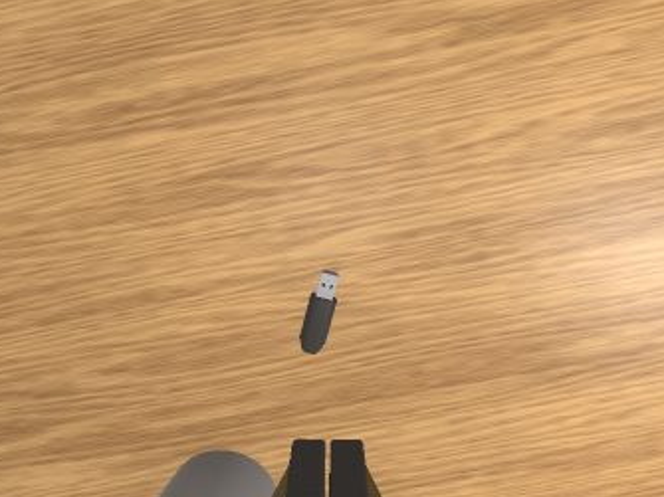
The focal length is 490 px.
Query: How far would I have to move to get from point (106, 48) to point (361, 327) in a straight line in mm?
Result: It comes to 169 millimetres.
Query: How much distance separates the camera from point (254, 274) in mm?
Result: Somewhere near 231 millimetres.
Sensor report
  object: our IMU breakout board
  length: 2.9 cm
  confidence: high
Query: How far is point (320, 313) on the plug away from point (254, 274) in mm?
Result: About 37 millimetres, straight-line.
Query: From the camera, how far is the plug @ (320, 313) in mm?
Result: Roughly 223 millimetres.
